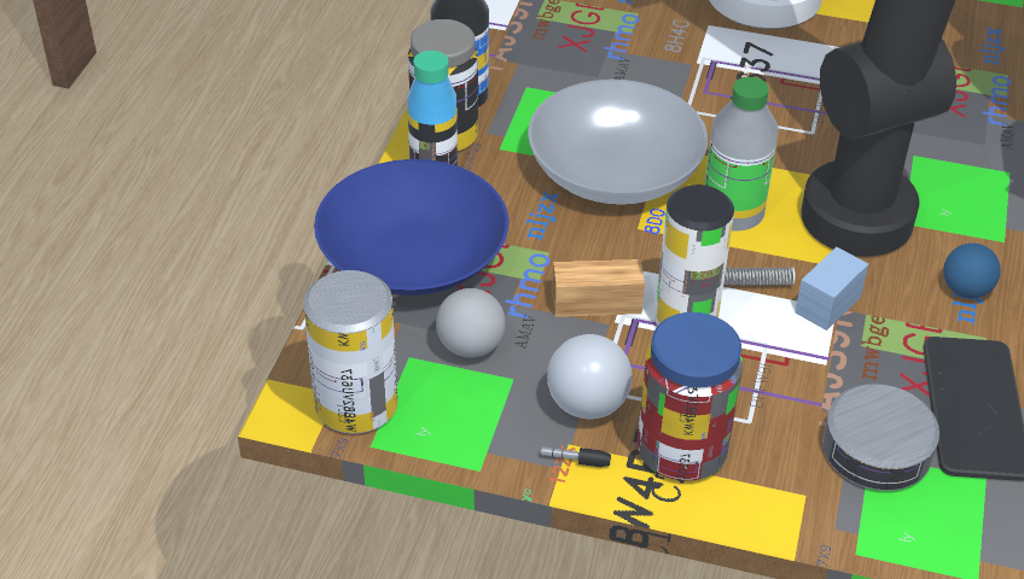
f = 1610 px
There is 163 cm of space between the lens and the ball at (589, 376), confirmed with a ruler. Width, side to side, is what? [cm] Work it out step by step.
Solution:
Depth ≈ 163.0 cm, as given
Endpoints: (560, 347), (619, 406)
Span in the image = √((619 − 560)² + (406 − 347)²) = 83 px
Real span = depth × span in the image ÷ focal length = 163.0 × 83 ÷ 1610 = 8.4 cm
